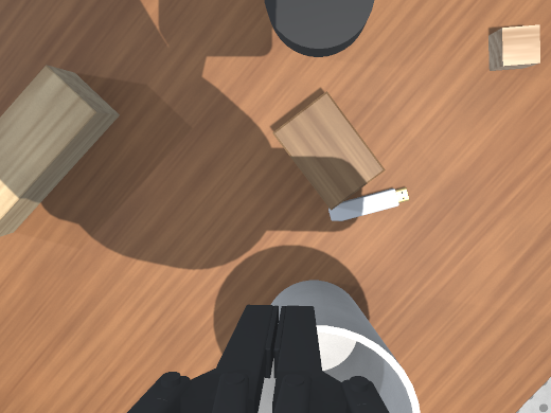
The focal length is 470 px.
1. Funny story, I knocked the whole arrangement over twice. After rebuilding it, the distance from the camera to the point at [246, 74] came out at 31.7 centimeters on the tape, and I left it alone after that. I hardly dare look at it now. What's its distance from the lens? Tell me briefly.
Depth: 31.7 centimeters.
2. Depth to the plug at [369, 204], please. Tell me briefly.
The camera is 31.7 centimeters from the plug at [369, 204].
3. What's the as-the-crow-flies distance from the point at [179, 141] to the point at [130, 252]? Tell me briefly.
It comes to 8.6 centimeters.
